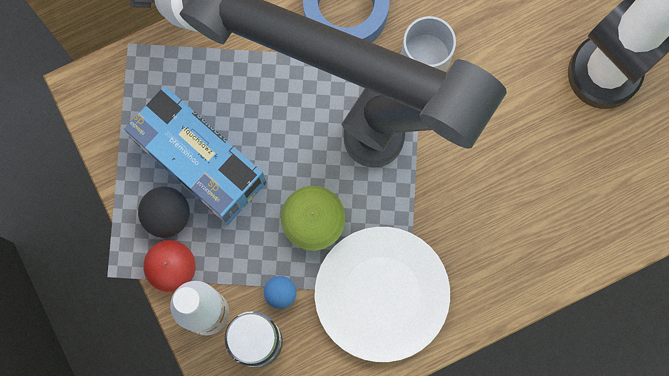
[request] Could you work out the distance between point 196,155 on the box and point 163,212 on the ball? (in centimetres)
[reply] 8 cm
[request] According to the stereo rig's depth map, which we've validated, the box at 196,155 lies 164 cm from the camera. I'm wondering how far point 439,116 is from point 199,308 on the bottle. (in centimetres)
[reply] 40 cm
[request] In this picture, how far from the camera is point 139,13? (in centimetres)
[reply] 247 cm
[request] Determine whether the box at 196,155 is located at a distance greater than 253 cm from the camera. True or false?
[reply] false
